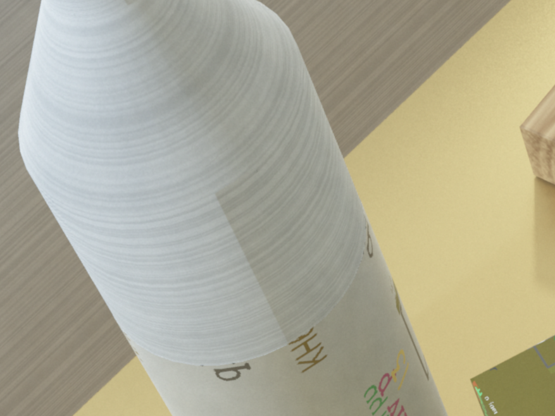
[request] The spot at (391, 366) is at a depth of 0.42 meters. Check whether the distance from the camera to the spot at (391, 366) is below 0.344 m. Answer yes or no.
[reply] No.
